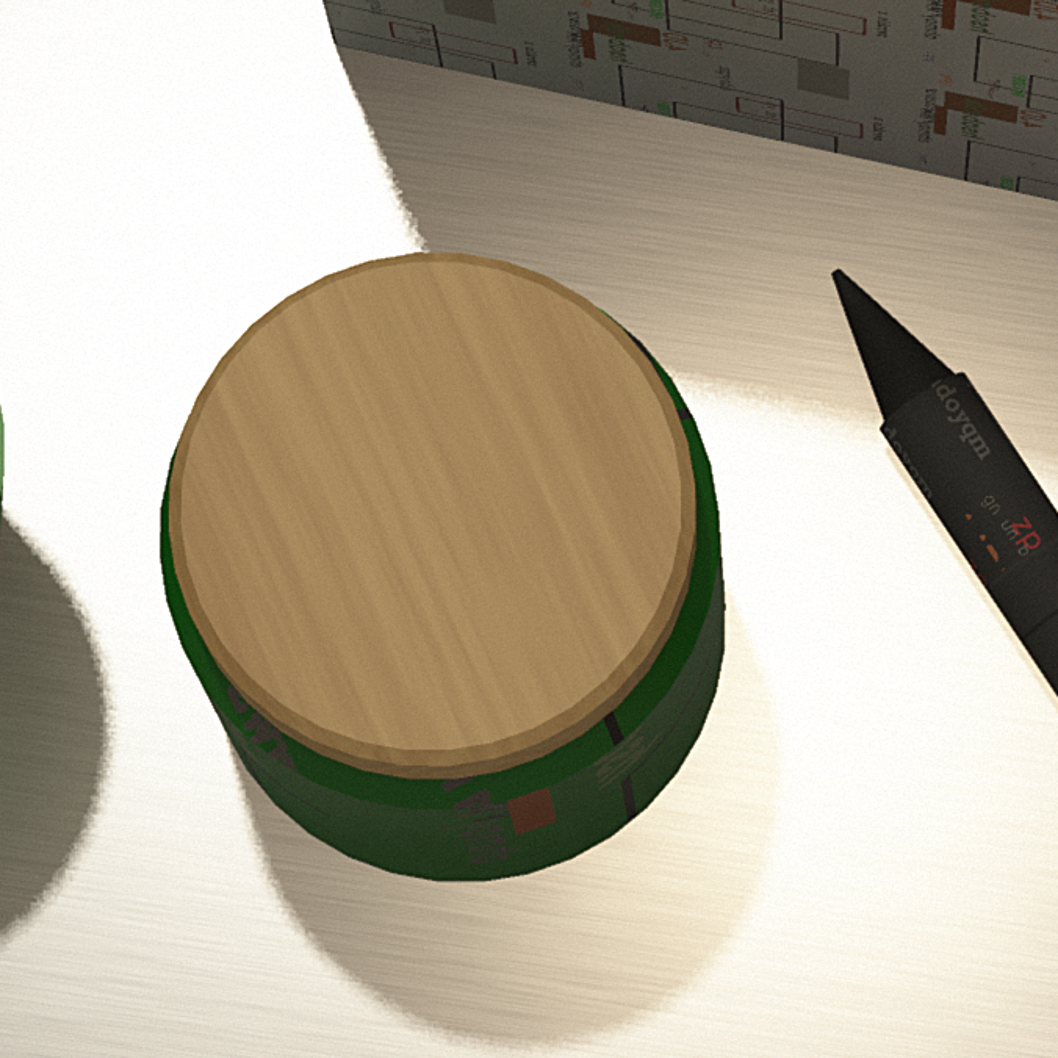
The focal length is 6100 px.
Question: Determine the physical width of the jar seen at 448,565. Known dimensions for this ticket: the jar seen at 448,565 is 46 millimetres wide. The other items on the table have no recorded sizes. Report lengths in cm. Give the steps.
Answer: Actual span ≈ 4.6 cm (from the question)
So the width is 4.6 cm.
